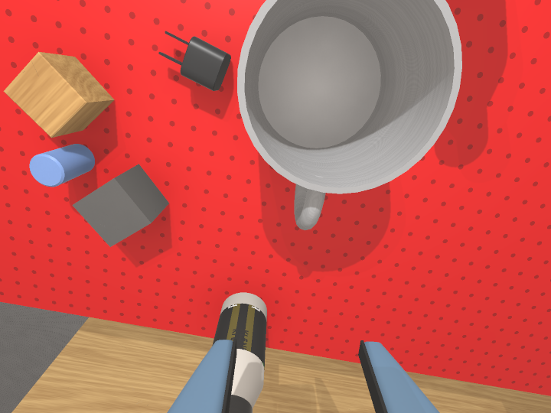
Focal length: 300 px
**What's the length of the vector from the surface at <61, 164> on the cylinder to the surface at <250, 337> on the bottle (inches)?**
approx. 7in

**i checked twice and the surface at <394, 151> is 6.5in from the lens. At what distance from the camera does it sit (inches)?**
6.5in

